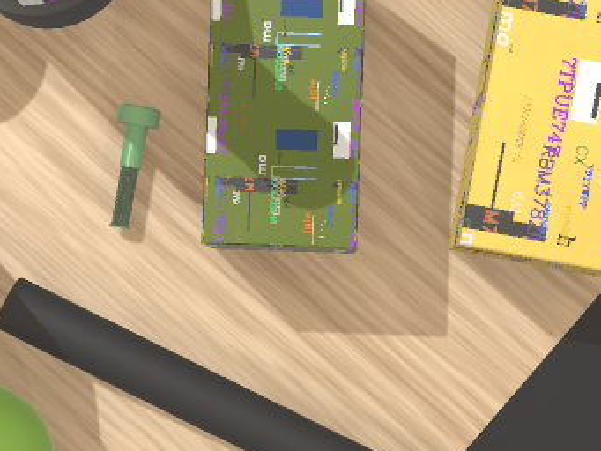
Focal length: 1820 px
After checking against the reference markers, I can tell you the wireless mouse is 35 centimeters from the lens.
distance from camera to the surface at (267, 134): 74 centimeters
